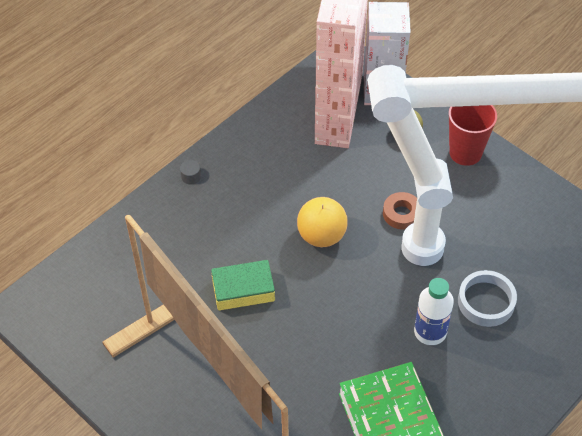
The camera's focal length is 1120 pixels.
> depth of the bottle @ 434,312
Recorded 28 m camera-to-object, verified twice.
About 1.68 m, going by the photo. Is 28 m a typo?
